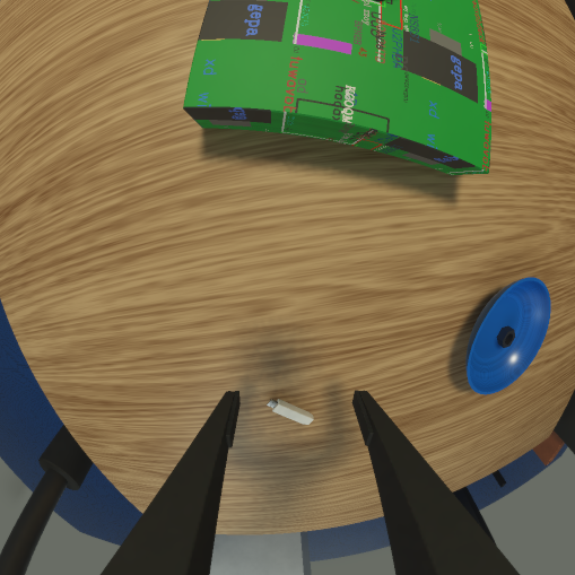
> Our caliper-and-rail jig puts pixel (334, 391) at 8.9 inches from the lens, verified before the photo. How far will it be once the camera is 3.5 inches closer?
5.4 inches
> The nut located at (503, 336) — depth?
About 8.2 inches
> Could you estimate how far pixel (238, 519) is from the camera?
About 12.2 inches
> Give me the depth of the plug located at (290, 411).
About 8.7 inches
